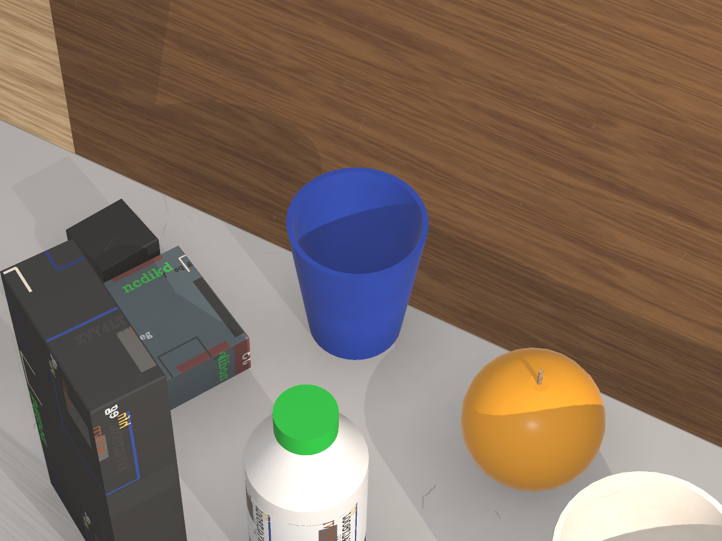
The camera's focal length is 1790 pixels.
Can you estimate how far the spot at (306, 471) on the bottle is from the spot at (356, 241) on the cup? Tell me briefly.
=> I'd say 202 mm.
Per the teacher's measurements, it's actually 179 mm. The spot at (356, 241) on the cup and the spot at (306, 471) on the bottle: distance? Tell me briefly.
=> Straight line: 179 mm.
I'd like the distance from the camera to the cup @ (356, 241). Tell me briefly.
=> 871 mm.
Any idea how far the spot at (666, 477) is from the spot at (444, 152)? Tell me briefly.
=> 452 mm
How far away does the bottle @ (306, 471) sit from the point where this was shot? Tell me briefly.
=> It's 721 mm away.
